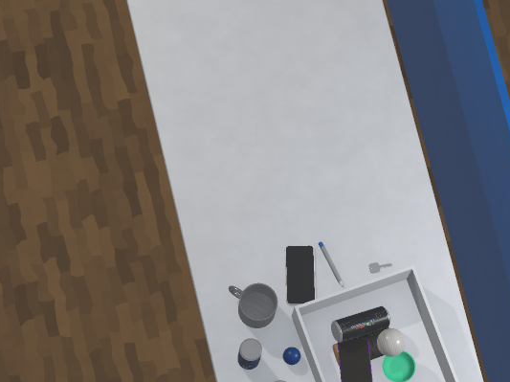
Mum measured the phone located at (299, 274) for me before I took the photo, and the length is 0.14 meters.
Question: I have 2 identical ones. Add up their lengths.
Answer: It works out to 0.28 meters.

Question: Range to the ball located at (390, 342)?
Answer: 4.42 meters.

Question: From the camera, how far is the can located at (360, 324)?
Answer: That's 4.44 meters.

